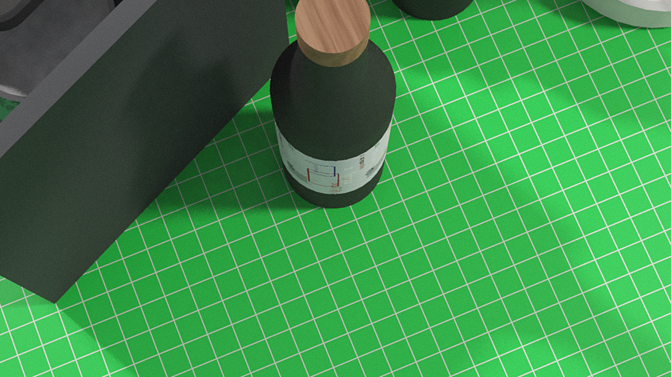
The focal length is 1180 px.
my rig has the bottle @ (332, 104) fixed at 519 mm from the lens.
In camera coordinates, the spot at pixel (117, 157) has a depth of 578 mm.
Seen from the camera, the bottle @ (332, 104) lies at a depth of 519 mm.
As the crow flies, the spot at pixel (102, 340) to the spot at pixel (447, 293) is 198 mm.
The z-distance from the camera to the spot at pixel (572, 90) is 699 mm.
